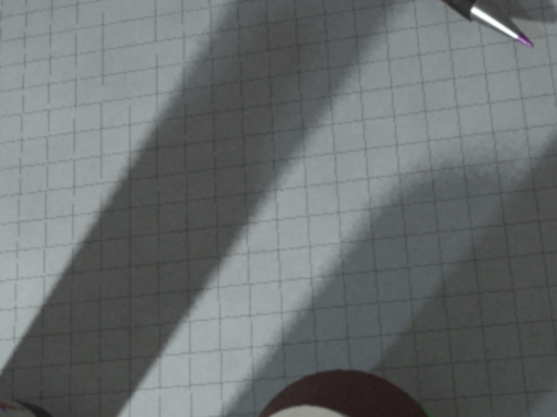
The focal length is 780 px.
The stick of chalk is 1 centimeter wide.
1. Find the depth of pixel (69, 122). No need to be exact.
approximately 38 centimeters
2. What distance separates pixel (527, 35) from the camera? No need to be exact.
approximately 33 centimeters
